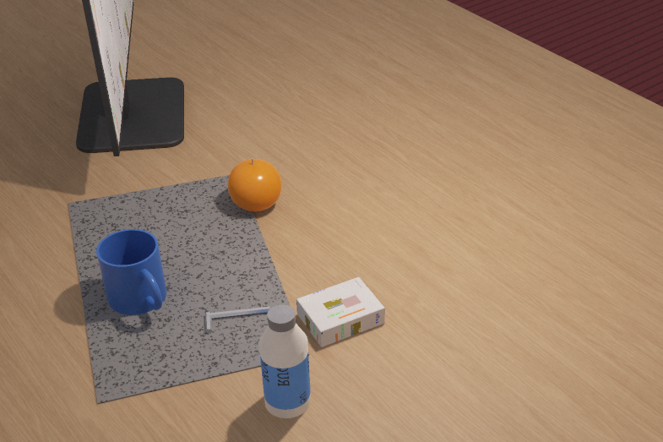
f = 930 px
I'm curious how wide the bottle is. 5.2 centimeters or so.
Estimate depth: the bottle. 101.4 centimeters or so.
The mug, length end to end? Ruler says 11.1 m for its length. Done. Roughly 11.1 centimeters. The 11.1 m figure must have the wrong number or unit.
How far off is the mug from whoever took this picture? About 115.8 centimeters.
